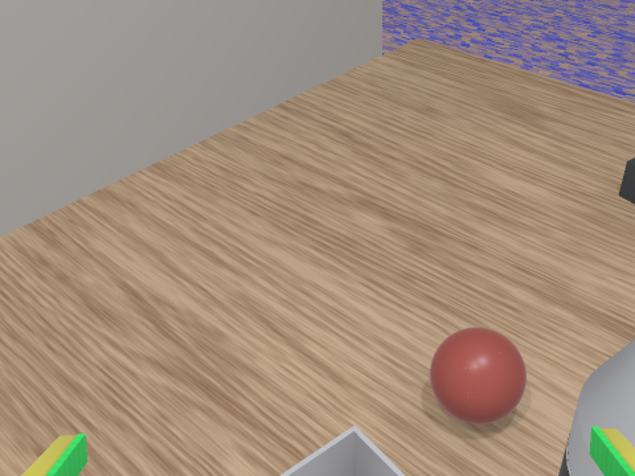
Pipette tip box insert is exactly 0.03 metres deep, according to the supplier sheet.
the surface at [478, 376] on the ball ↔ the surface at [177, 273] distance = 0.23 metres.
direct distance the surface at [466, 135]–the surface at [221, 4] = 0.26 metres.
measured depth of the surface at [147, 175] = 0.58 metres.
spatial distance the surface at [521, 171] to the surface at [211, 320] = 0.28 metres.
